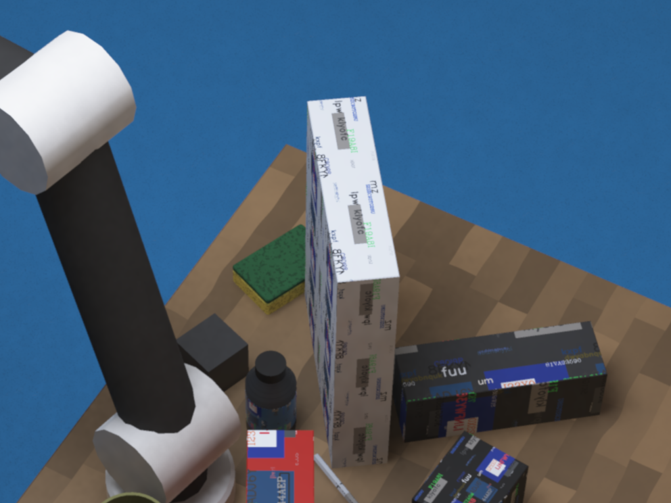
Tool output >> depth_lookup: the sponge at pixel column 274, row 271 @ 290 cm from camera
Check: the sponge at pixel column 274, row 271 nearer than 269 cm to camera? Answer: No.
